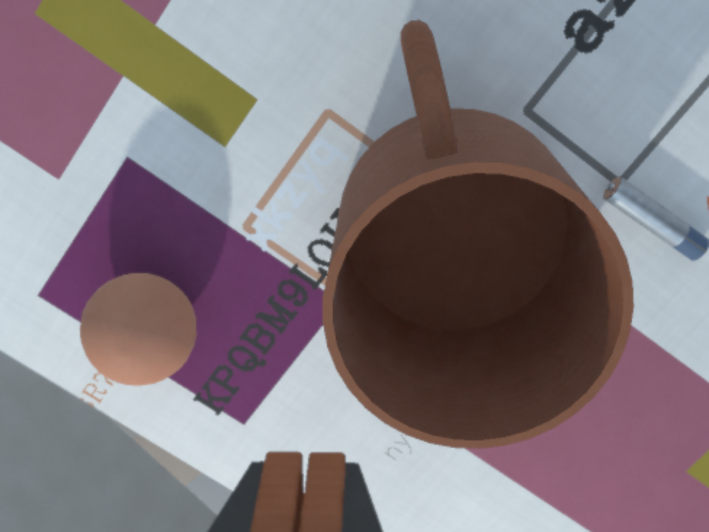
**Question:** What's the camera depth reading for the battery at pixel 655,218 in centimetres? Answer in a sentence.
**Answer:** I'd say 31.5cm.

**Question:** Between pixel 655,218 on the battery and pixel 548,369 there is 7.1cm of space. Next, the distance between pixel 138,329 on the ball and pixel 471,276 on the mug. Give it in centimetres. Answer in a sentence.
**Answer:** It comes to 11.7cm.

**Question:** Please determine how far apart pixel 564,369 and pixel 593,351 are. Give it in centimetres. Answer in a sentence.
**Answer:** I get 1.3cm.

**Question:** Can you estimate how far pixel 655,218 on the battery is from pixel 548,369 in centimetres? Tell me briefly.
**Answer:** Straight line: 7.1cm.

